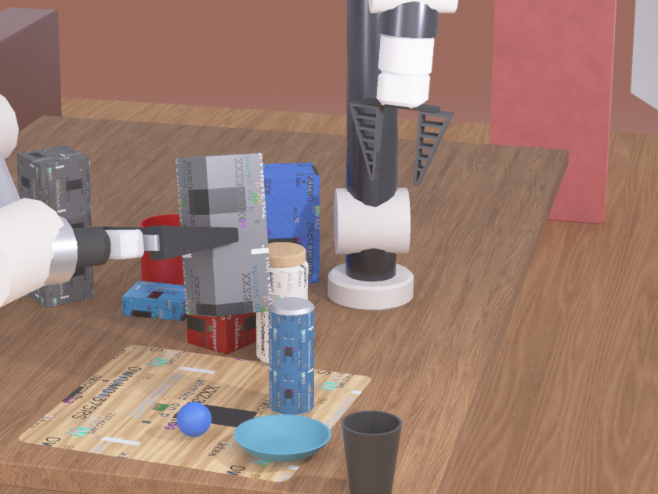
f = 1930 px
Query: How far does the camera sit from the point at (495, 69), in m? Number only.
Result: 5.67
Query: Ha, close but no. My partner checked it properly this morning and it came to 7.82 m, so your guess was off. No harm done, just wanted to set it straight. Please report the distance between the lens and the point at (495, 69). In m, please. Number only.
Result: 7.82
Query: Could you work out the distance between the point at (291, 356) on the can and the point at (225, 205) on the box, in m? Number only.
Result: 0.27
